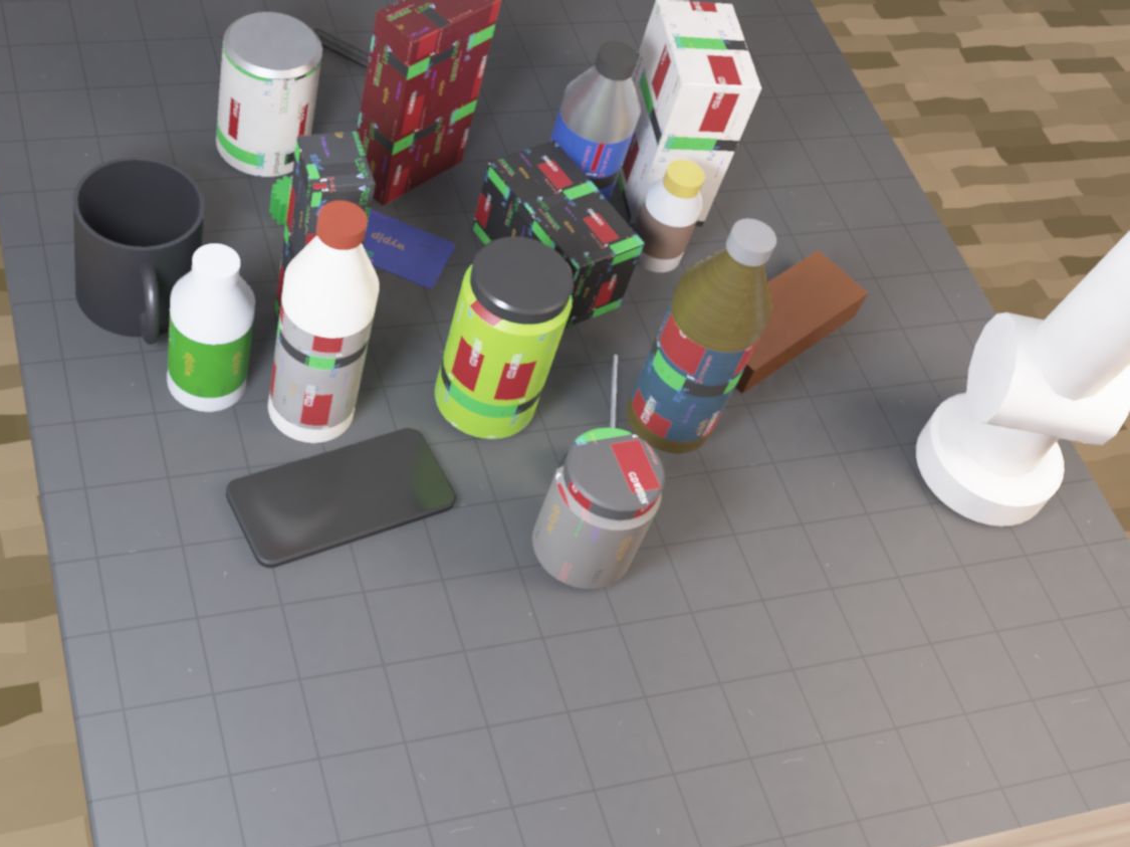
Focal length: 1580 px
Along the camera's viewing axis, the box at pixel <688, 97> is 119.2cm out.
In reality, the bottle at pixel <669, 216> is 4.3cm wide.
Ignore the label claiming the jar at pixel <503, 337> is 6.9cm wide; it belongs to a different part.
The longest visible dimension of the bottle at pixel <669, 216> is 9.5cm.
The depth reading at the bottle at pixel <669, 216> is 122.3cm.
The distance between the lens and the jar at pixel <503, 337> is 104.4cm.
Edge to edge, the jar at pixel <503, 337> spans 7.2cm.
